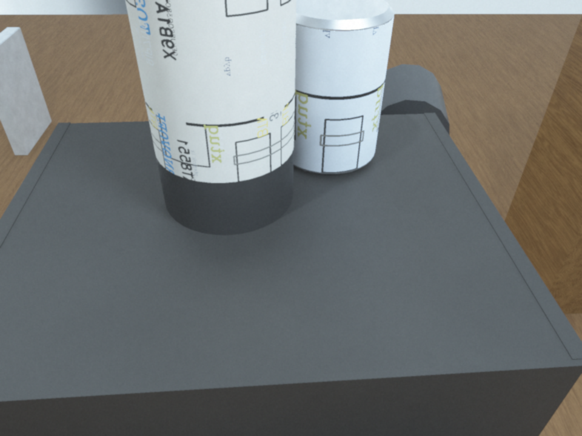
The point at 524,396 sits 9.8 inches from the camera.
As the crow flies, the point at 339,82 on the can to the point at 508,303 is 6.4 inches.
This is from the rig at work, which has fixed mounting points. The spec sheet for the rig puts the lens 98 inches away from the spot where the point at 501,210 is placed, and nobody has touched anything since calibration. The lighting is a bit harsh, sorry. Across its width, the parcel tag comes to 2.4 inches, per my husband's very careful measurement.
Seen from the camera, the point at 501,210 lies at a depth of 98 inches.
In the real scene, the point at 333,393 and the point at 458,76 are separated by 155.1 inches, point to point.
